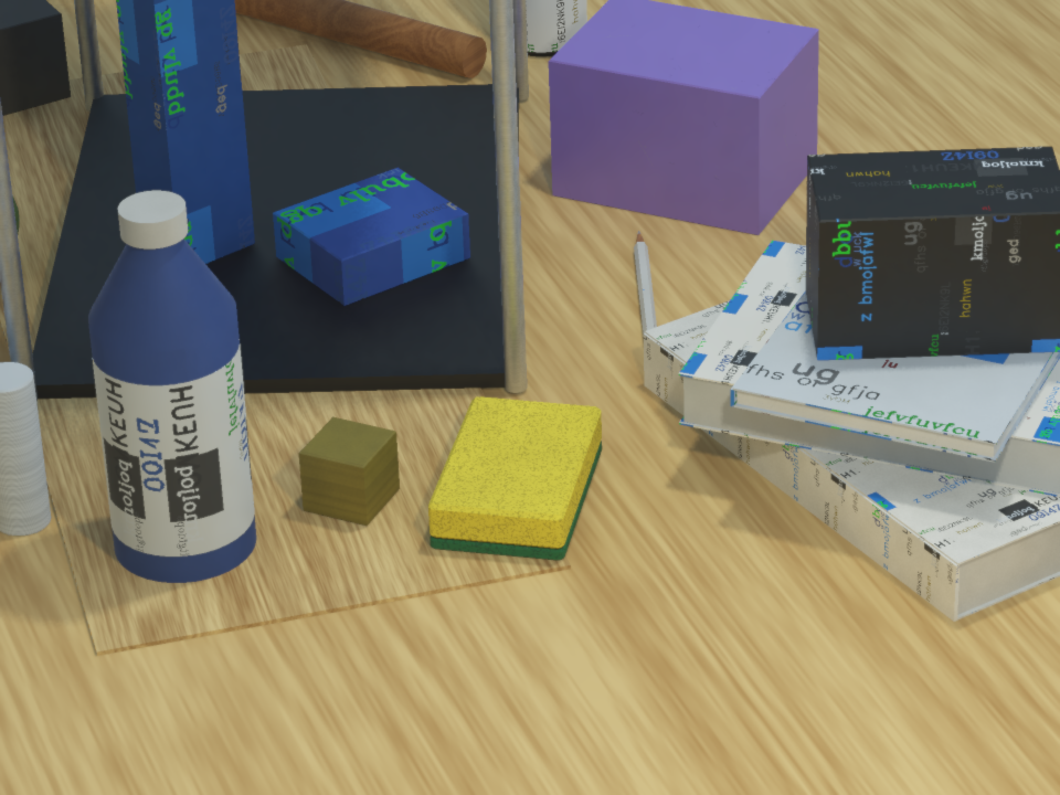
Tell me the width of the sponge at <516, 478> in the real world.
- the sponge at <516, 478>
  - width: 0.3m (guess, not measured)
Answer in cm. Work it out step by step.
Distance from the camera: about 164.6 cm
Opposite edges: (443, 471), (589, 484)
Size in pixels = sqrt((589 - 443)^2 + (484 - 471)^2) = 147 px
Focal length: about 3490 px
Actual size = distance from the camera * size in pixels / focal length = 164.6 * 147 / 3490 = 6.9 cm
